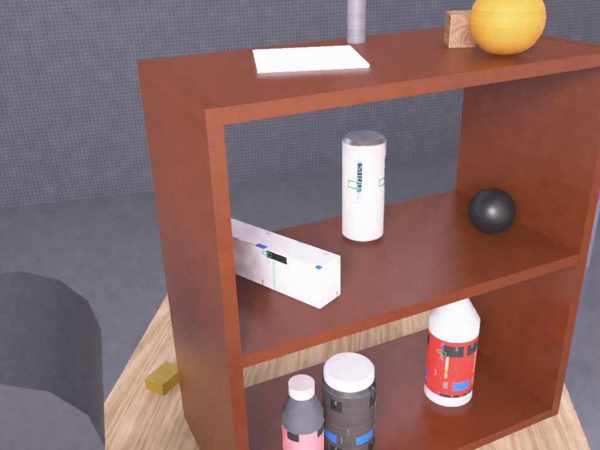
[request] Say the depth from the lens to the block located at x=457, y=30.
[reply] roughly 700 millimeters
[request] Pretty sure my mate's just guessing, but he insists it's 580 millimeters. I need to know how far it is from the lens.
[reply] roughly 700 millimeters
